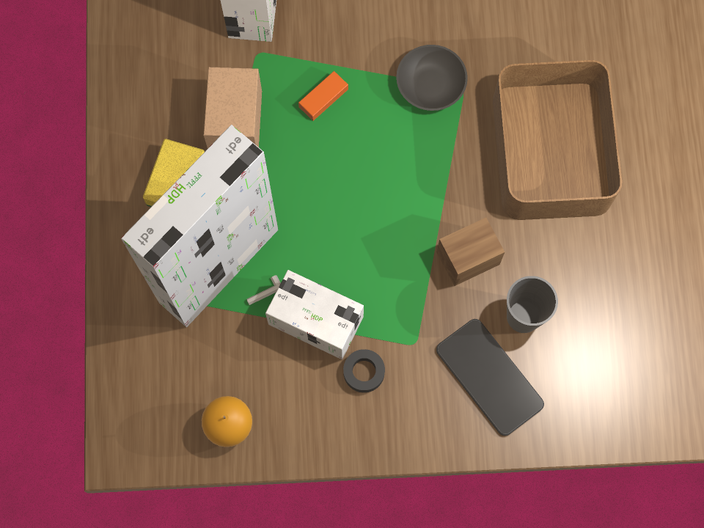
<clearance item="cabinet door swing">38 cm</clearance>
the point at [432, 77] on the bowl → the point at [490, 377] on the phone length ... 45 cm
